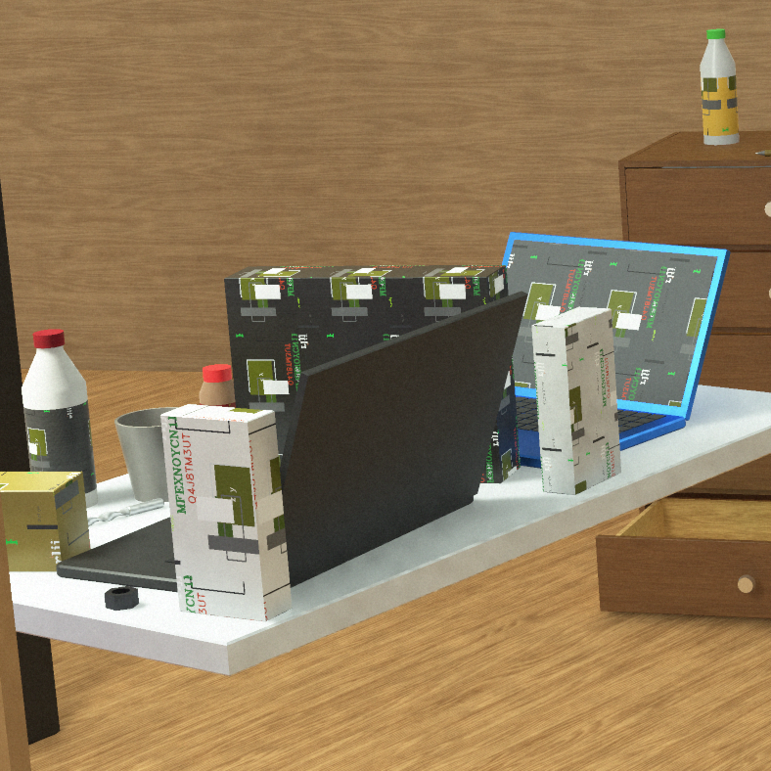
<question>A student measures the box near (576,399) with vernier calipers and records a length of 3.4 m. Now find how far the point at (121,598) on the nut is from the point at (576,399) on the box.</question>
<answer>~0.51 m</answer>
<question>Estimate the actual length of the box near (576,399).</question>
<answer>I think there's been a mix-up: it looks like 0.18 m, not 3.4 m.</answer>
